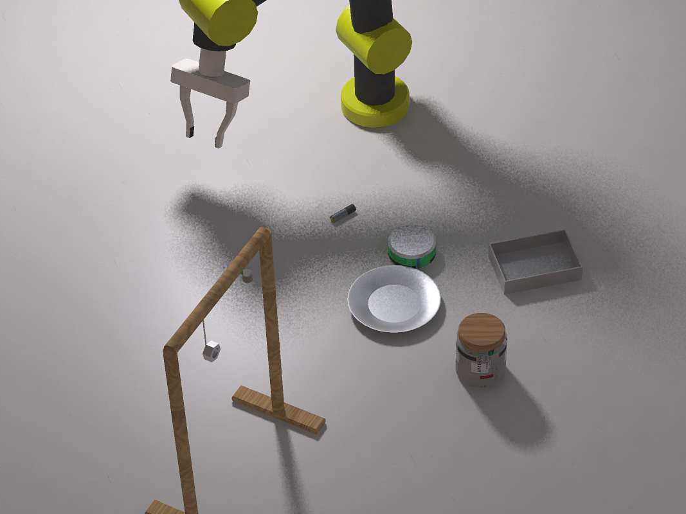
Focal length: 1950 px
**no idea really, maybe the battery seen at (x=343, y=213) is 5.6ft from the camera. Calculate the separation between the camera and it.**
11.5ft.

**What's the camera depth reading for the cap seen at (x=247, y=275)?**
9.4ft.

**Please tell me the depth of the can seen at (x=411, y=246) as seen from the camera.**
11.2ft.

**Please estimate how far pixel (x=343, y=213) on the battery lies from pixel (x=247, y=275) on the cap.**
2.2ft.

